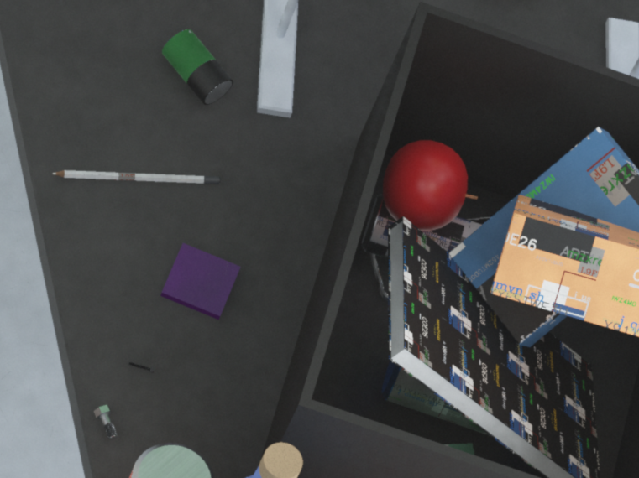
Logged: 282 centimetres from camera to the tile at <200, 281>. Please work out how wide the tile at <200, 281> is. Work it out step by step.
Distance ≈ 282.0 cm, as given
Edges: (171, 269), (229, 293)
Span in pixels = sqrt((229 - 171)^2 + (293 - 269)^2) = 63 px
Focal length ≈ 3120 px
True span = distance * span in pixels / focal length = 282.0 * 63 / 3120 = 5.7 cm
